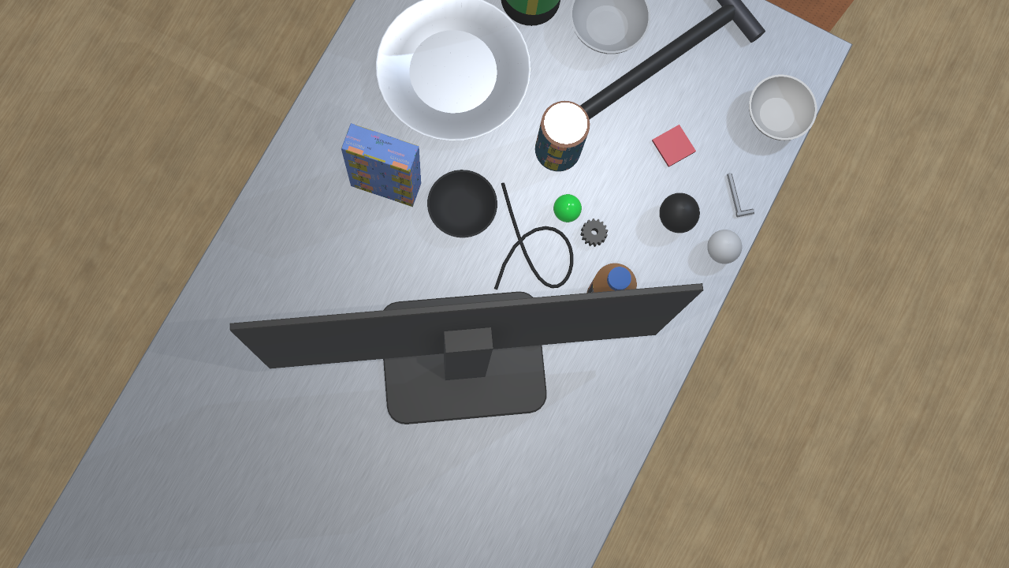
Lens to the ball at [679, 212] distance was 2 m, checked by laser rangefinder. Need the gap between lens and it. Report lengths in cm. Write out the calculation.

Depth ≈ 200.0 cm (as stated)
There's nothing to calculate: the depth is 200.0 cm.
